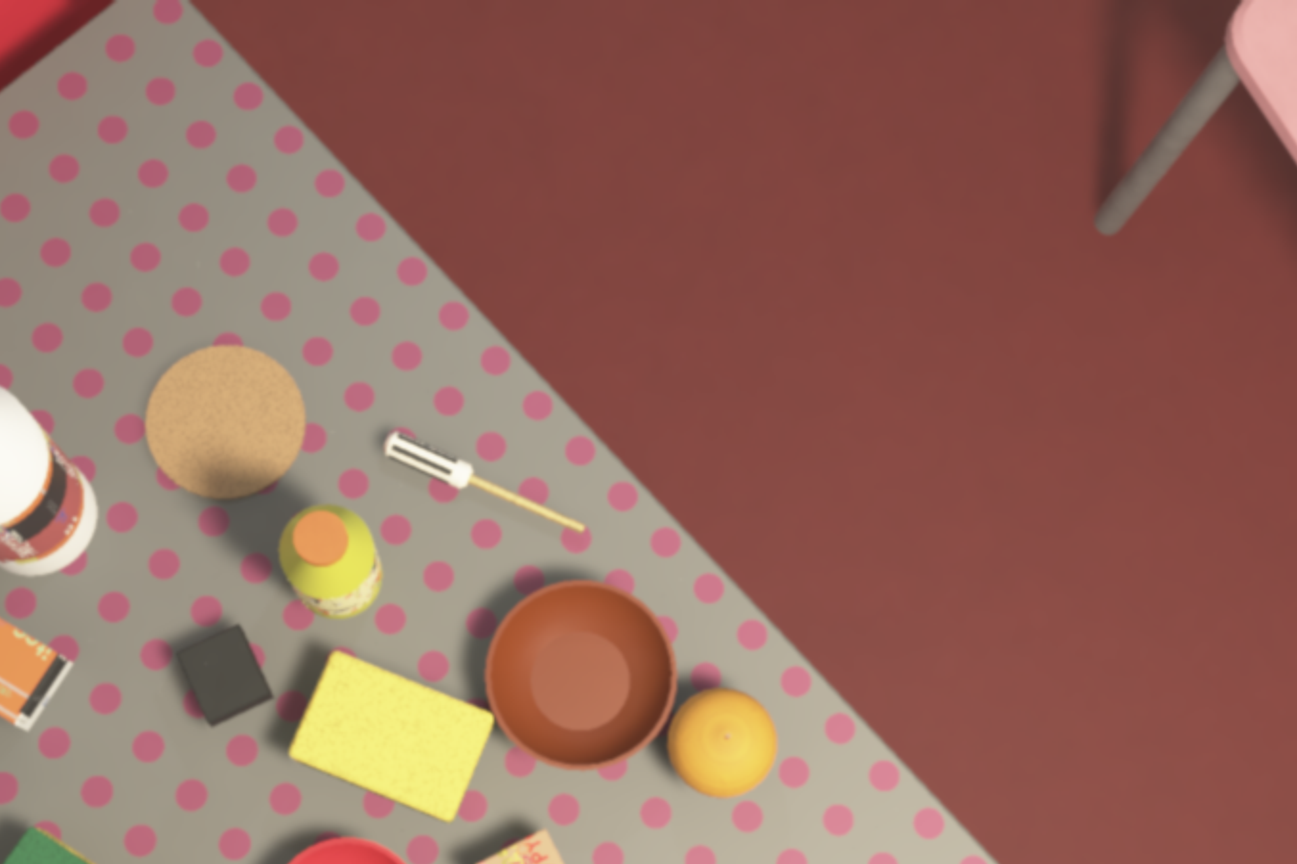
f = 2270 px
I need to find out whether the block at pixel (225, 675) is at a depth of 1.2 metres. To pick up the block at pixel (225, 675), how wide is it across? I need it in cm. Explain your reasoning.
Distance from the camera ≈ 136.9 cm
Opposite edges: (194, 690), (256, 661)
Size in pixels = √((256 - 194)² + (690 - 661)²) = 68 px
True size = distance from the camera × size in pixels / focal length = 136.9 × 68 / 2270 = 4.1 cm
